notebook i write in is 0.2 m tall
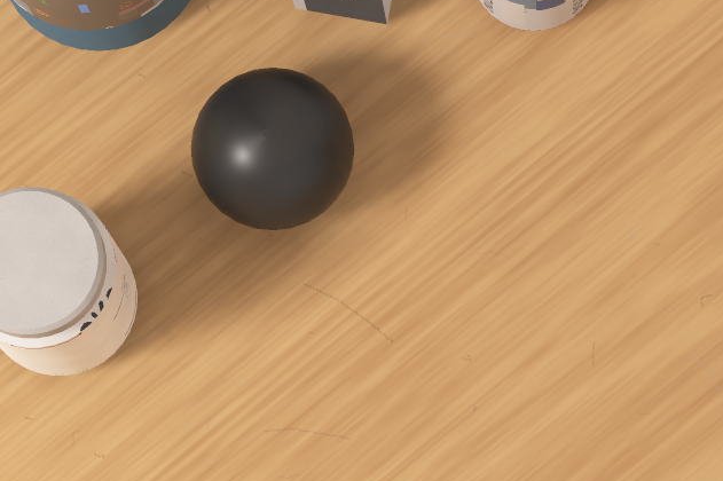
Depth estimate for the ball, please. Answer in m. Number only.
1.6
